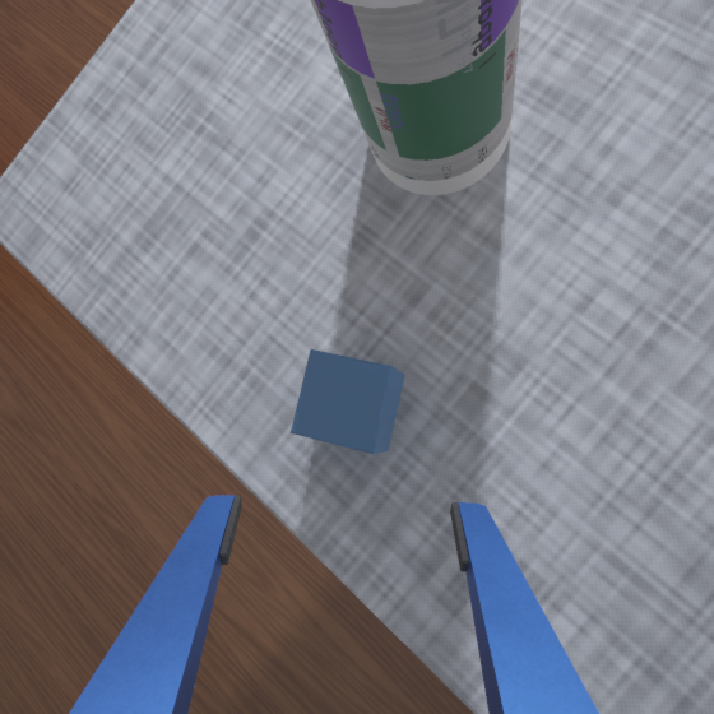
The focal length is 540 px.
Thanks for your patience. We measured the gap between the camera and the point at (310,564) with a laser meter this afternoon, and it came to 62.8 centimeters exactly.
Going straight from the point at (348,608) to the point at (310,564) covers 6.5 centimeters.
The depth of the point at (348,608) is 61.1 centimeters.
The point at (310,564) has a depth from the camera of 62.8 centimeters.
